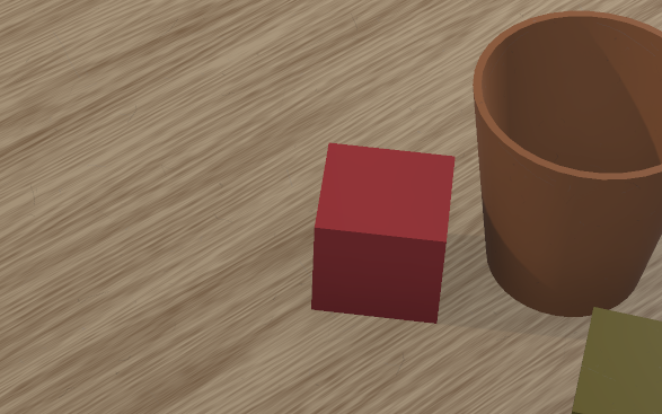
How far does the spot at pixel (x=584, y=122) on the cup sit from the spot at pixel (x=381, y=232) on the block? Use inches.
About 4 inches apart.
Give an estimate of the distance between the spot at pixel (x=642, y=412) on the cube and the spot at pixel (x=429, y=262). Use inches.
~3.9 inches
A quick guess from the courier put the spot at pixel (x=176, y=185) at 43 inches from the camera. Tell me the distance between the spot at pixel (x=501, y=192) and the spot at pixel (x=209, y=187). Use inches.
I'd say 5.2 inches.
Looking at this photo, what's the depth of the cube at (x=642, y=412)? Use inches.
Somewhere near 23.8 inches.
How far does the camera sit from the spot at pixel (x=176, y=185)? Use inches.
About 28.8 inches from the camera.
